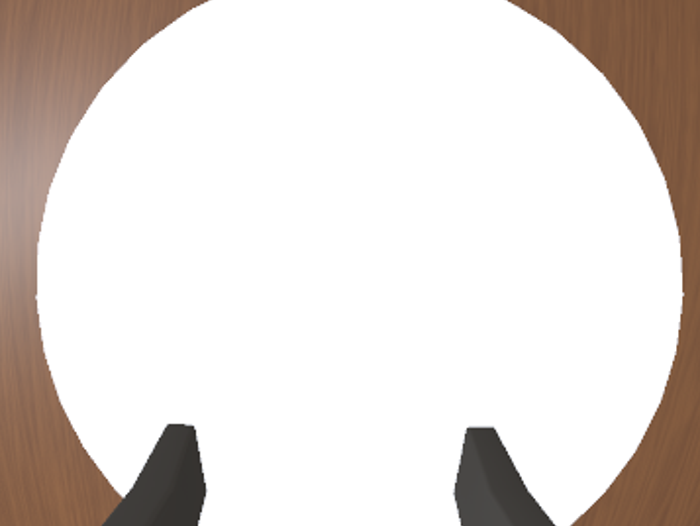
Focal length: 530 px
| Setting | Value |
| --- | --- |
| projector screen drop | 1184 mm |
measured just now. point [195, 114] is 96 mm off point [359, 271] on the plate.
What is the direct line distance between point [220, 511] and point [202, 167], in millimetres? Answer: 162 mm.
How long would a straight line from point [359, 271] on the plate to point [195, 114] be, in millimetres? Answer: 96 mm.
